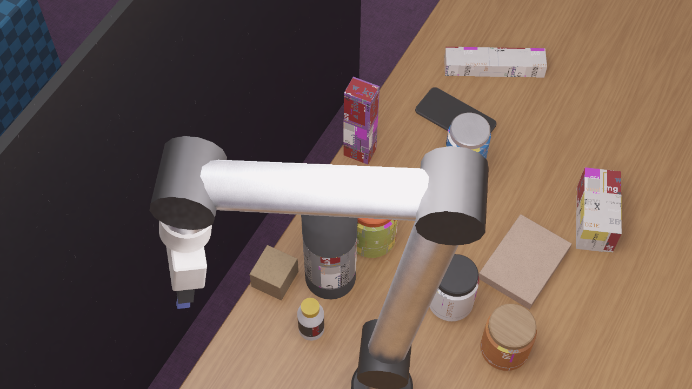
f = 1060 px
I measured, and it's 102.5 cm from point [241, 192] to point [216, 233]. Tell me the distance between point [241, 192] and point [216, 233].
102.5 cm
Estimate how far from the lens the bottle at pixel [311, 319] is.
Around 127 cm
